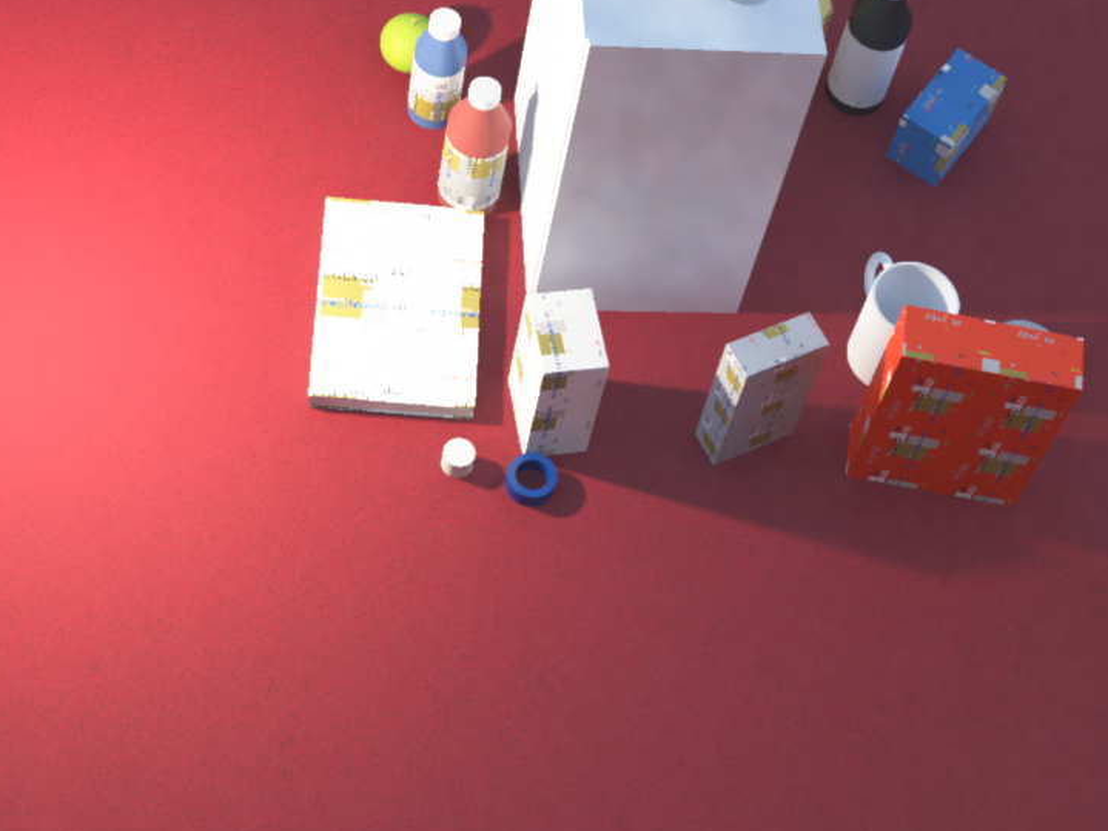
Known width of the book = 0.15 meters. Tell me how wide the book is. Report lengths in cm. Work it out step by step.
Actual size ~ 15.0 cm (as stated)
There's nothing to calculate: the width is 15.0 cm.
